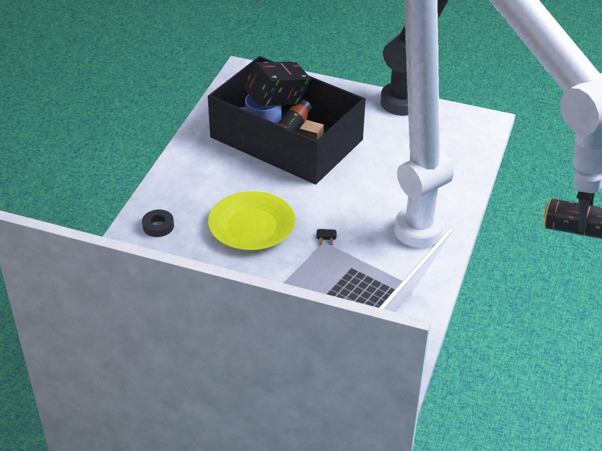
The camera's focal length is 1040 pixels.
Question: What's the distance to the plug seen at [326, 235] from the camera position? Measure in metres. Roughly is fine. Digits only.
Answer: 2.2

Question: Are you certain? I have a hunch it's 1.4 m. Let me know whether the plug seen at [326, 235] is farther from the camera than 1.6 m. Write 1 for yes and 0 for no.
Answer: 1

